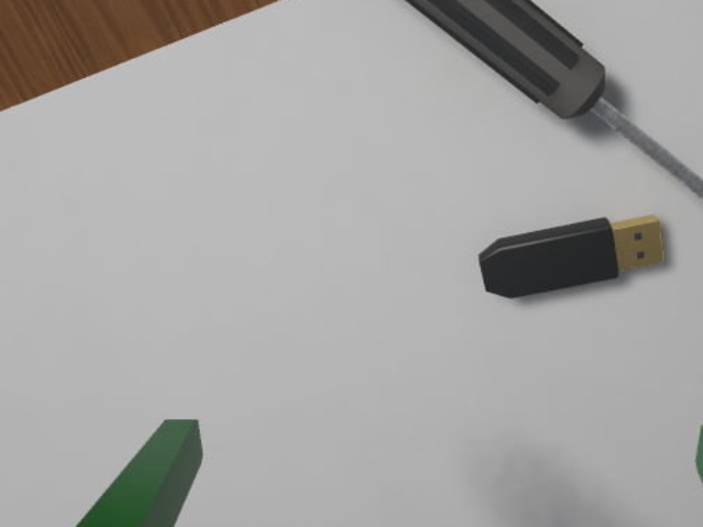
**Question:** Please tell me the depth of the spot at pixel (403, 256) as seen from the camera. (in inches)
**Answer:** about 9 inches

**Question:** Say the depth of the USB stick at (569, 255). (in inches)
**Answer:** about 8 inches

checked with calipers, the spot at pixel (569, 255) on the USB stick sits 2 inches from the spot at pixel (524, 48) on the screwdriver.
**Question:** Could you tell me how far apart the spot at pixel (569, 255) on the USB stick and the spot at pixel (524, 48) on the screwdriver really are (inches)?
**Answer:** 2 inches

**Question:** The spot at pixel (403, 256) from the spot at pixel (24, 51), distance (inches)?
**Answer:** about 4 inches

